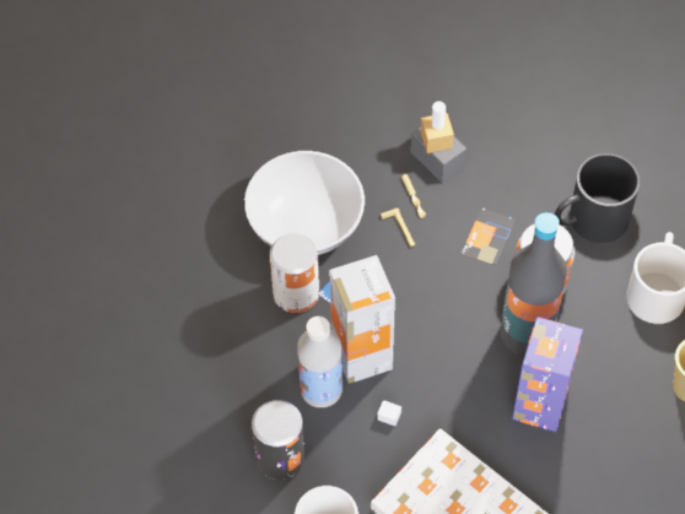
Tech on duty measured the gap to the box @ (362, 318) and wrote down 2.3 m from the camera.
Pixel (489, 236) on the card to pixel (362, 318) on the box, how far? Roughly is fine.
0.4 m
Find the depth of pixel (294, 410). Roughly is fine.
2.3 m
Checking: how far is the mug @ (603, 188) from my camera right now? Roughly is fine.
2.6 m
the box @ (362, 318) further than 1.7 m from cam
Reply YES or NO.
YES
